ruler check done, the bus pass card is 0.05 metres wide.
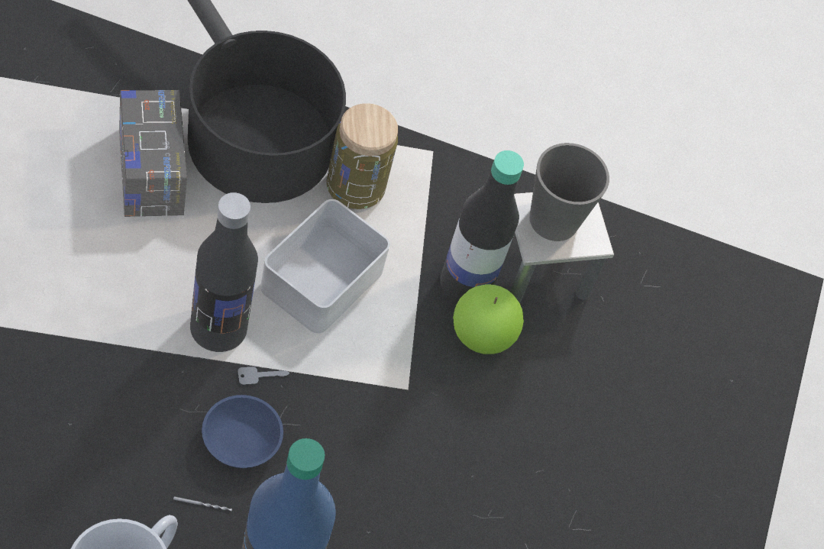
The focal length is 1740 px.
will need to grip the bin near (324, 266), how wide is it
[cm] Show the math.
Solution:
Distance from the camera ≈ 187.0 cm
Endpoints: (281, 307), (367, 223)
Size in the image = √((367 - 281)² + (307 - 223)²) = 120 px
Real size = distance from the camera · size in the image / focal length = 187.0 · 120 / 1740 = 12.9 cm
